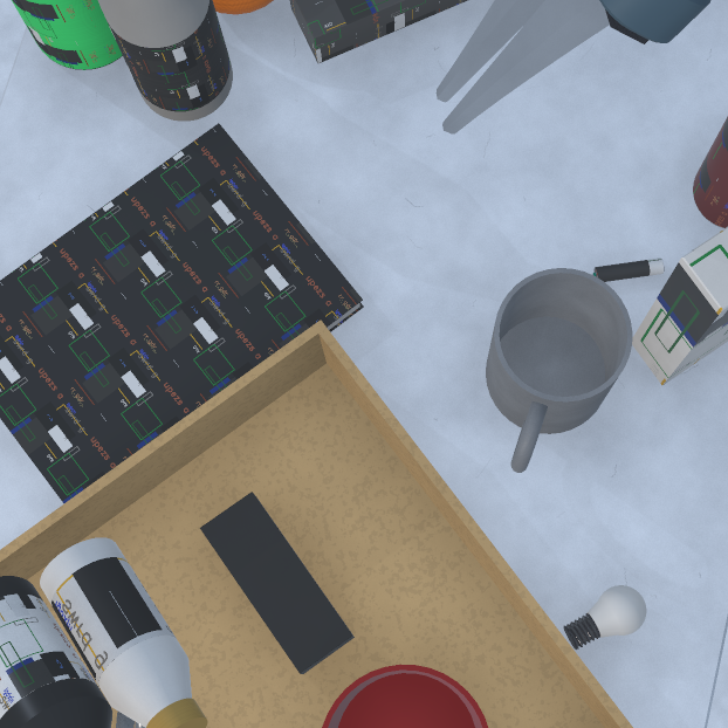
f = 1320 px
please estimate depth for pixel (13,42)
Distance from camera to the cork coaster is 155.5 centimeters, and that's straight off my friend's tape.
161 centimeters
